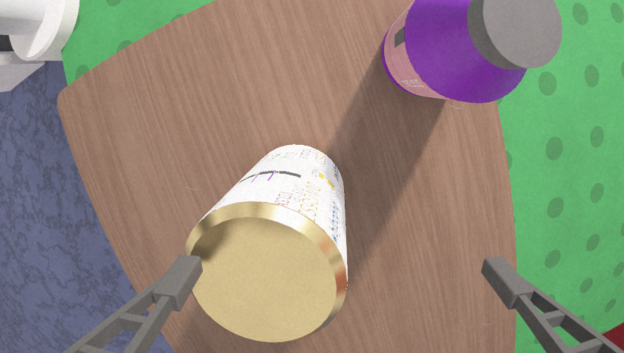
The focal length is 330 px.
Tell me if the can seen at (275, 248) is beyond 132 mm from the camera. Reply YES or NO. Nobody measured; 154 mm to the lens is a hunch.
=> NO.
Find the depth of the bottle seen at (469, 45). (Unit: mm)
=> 95 mm.
